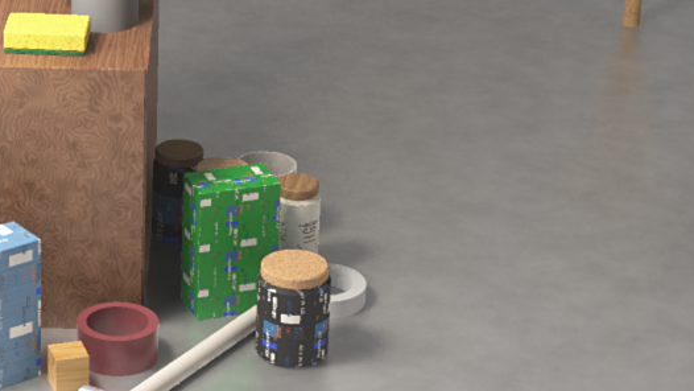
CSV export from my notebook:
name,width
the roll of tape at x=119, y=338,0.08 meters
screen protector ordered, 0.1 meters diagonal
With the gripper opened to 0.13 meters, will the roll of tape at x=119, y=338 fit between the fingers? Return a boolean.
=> true
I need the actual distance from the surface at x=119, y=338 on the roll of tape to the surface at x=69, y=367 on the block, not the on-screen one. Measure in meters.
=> 0.06 meters
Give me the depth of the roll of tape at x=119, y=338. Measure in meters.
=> 2.55 meters
